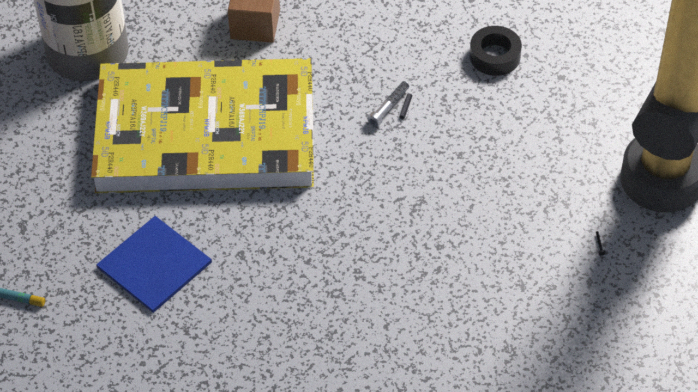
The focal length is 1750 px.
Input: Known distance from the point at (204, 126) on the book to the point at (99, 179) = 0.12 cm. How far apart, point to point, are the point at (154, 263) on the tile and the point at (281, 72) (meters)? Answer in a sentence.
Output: It's about 0.26 metres.
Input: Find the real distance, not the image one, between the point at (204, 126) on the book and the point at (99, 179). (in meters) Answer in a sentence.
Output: I think there's been a mix-up: it looks like 0.12 metres, not 0.12 cm.
